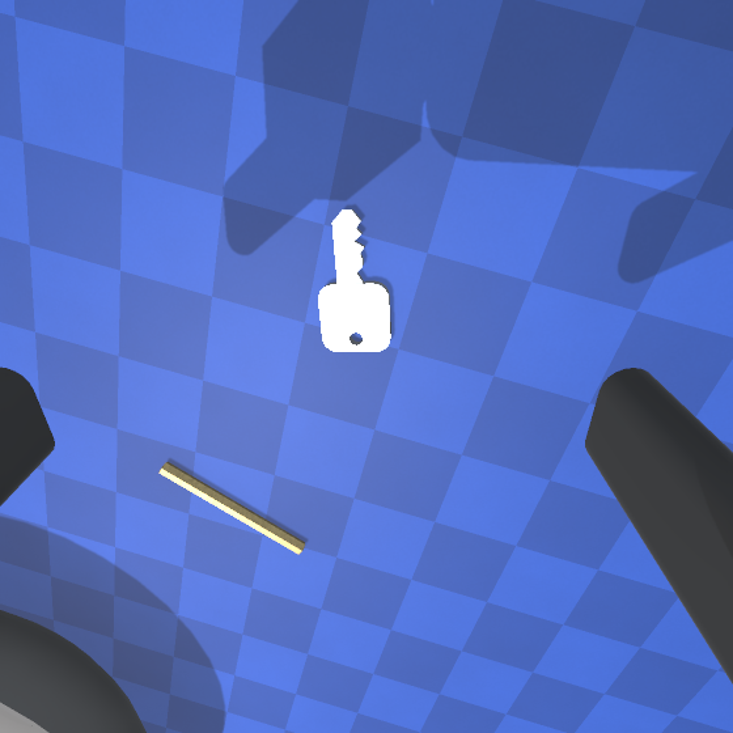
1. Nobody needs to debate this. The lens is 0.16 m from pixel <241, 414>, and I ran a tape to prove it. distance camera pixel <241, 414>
The distance from the camera to pixel <241, 414> is 0.16 m.
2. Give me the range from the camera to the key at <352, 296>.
The distance between the lens and the key at <352, 296> is 0.13 m.
